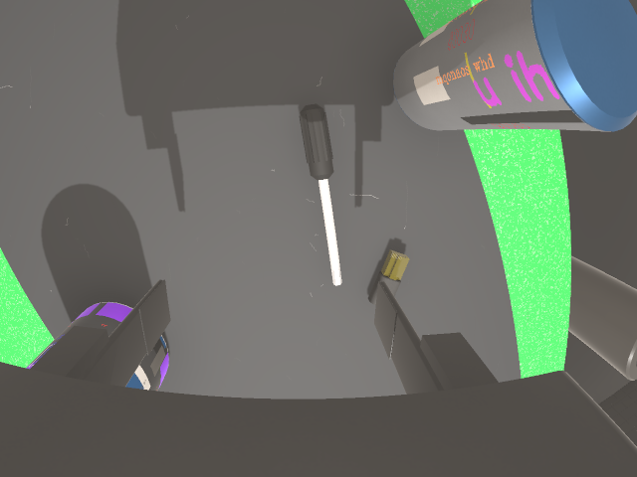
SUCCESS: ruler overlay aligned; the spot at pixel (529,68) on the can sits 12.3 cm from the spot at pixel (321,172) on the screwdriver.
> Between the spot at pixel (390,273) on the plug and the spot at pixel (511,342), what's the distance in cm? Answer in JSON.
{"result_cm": 13.2}
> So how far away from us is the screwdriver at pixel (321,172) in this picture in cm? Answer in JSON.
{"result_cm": 18.7}
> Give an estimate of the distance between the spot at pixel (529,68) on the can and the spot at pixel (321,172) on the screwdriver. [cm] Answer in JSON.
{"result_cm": 12.3}
